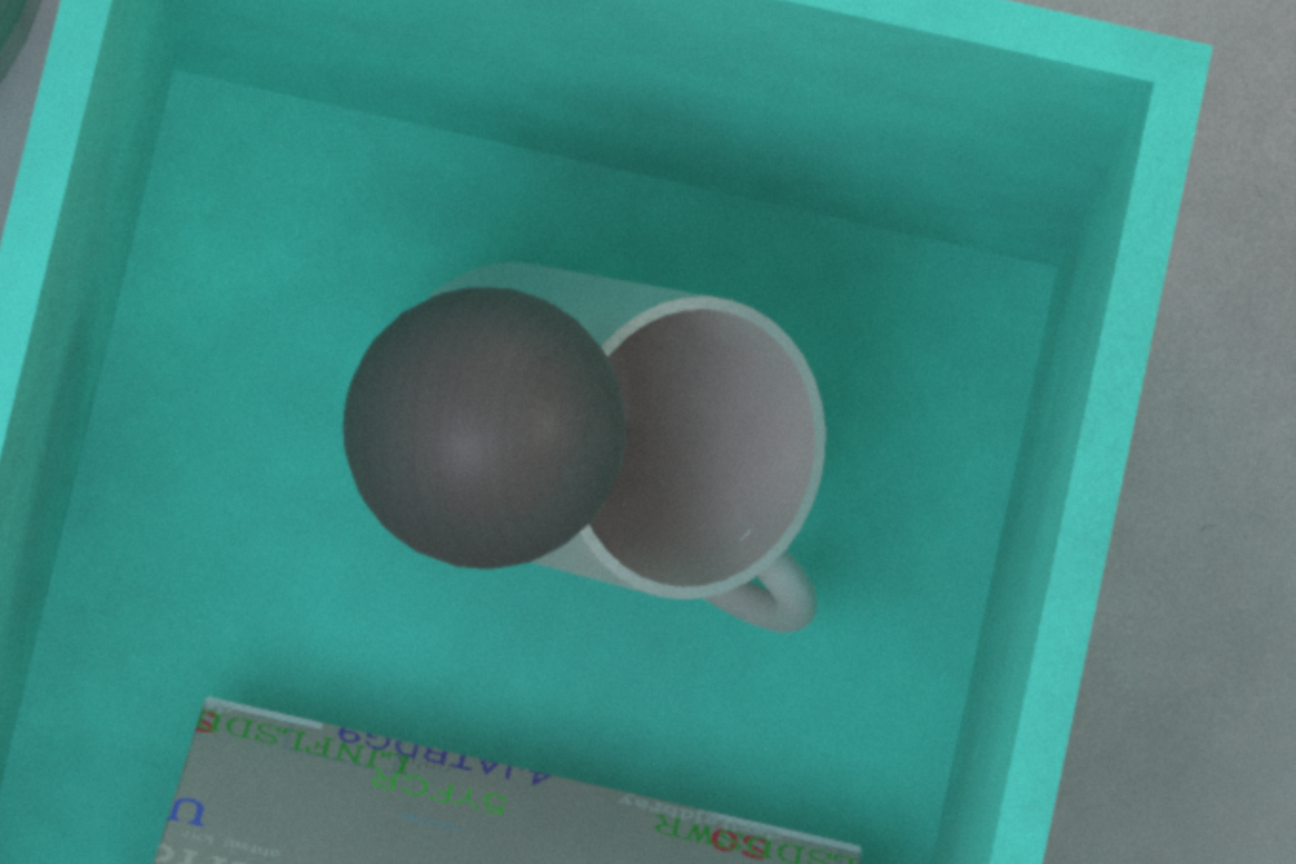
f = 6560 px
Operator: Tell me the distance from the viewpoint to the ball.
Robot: approximately 1.51 m
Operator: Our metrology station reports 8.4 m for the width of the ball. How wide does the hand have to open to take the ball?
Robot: It looks closer to 0.07 m, so I'd double-check that 8.4 m.
